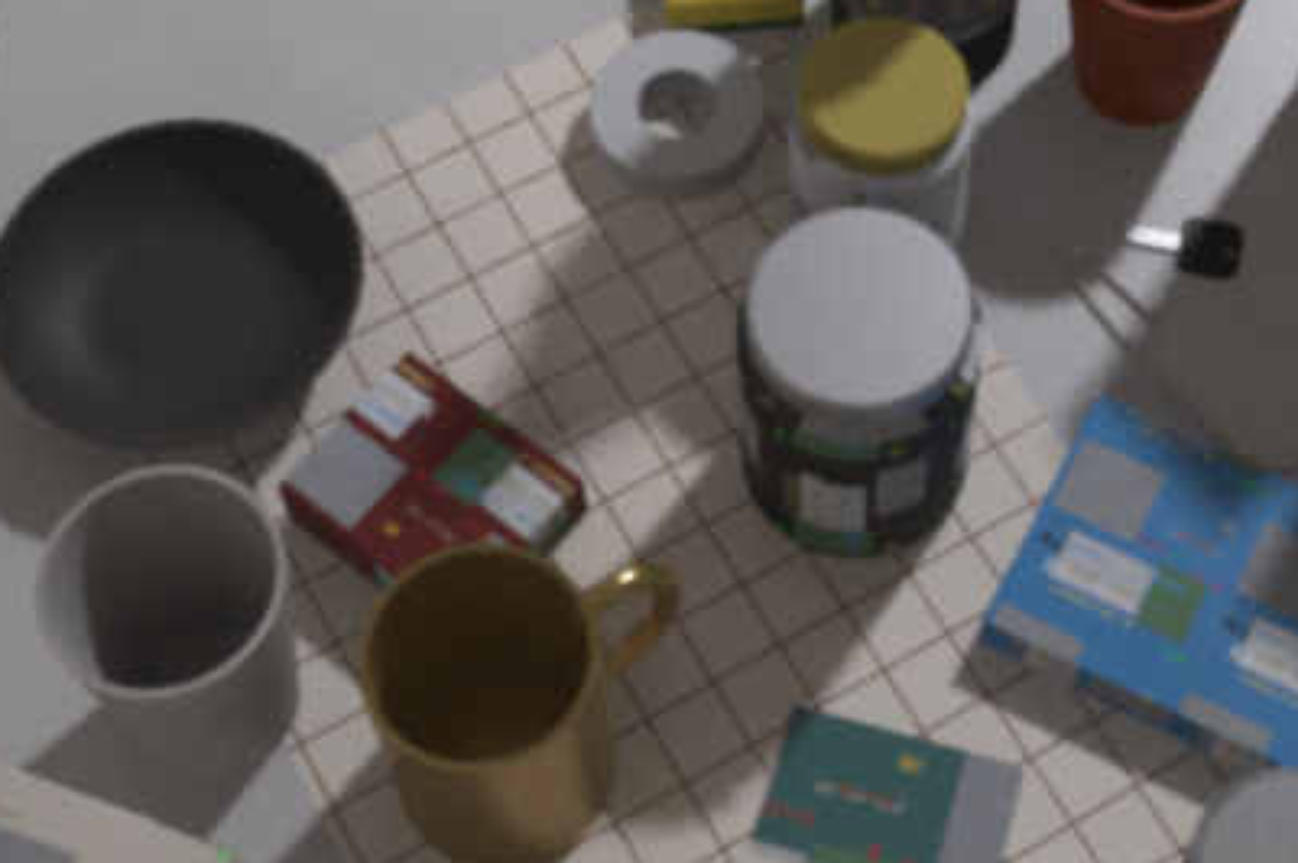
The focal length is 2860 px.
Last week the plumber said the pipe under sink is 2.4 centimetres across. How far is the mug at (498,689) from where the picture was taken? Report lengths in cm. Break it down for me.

Actual span ≈ 8.7 cm
Edges: (362, 641), (612, 731)
Apparent span = √((612 − 362)² + (731 − 641)²) = 266 px
Distance = focal length × actual span ÷ apparent span = 2860 × 8.7 ÷ 266 = 93.5 cm
